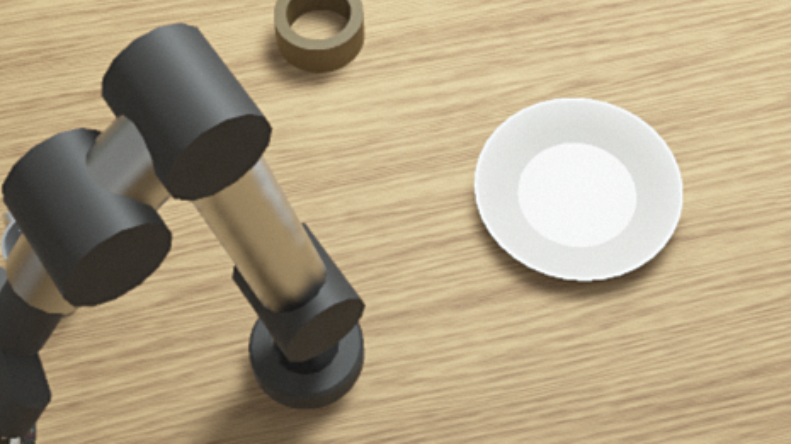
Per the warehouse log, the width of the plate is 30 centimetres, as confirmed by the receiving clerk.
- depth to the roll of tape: 249 centimetres
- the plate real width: 30 centimetres
